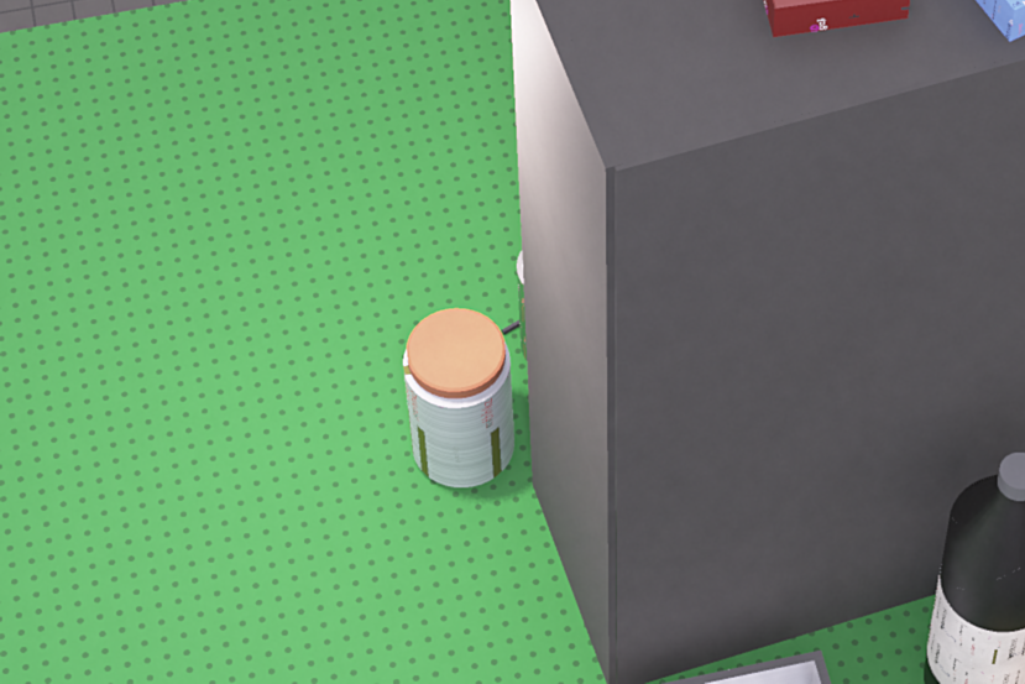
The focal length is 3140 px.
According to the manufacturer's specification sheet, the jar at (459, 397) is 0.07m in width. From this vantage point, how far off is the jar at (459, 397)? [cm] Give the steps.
Actual size = 7.0 cm (given)
Endpoints: (407, 401), (510, 395)
Size in the image = √((510 − 407)² + (401 − 395)²) = 103 px
Distance from the camera = focal length × actual size / size in the image = 3140 × 7.0 / 103 = 213.4 cm
